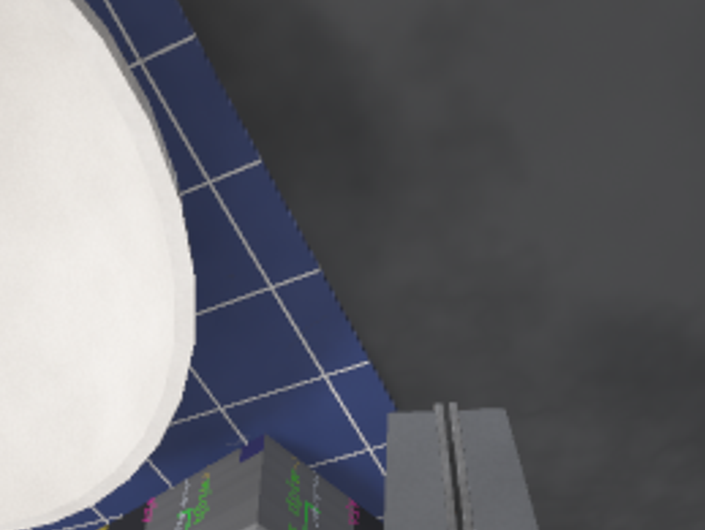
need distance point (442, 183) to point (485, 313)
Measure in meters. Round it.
0.03
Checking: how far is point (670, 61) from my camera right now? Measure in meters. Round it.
0.13
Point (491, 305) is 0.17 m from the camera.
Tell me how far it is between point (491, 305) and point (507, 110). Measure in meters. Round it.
0.05
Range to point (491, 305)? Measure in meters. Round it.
0.17
